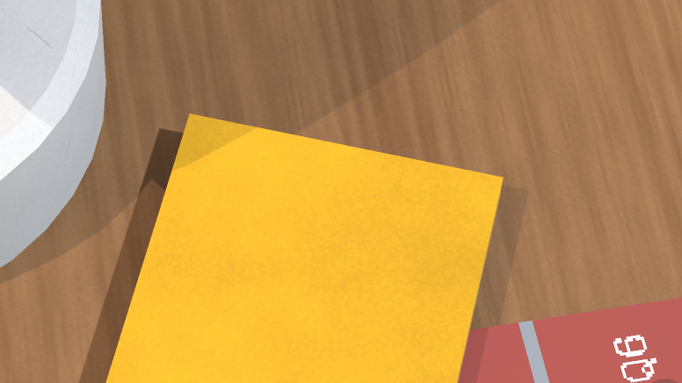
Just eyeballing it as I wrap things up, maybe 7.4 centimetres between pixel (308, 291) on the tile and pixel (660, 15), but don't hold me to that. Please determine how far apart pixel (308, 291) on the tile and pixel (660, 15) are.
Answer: 10 centimetres
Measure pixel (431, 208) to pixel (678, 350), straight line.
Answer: 5.2 centimetres
